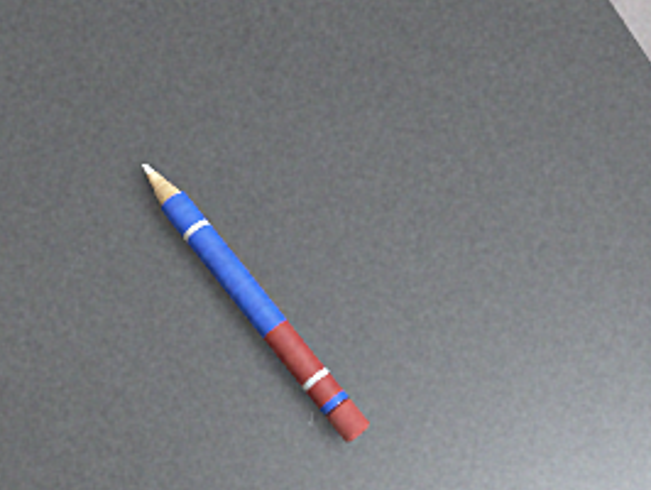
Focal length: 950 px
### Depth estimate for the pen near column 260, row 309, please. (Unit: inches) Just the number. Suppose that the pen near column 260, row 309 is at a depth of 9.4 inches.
9.4

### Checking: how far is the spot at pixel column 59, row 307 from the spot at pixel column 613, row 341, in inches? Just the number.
5.8

